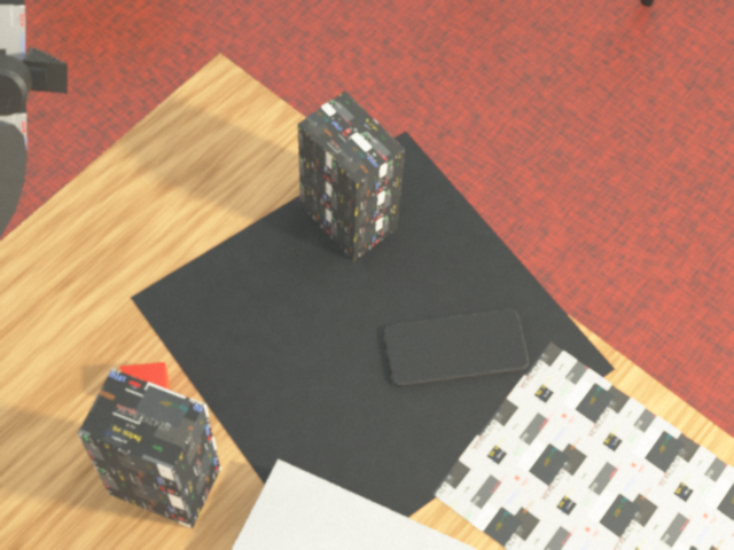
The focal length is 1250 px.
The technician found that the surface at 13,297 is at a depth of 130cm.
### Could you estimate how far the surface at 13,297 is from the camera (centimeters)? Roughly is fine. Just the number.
130

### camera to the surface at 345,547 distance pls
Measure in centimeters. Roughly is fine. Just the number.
115

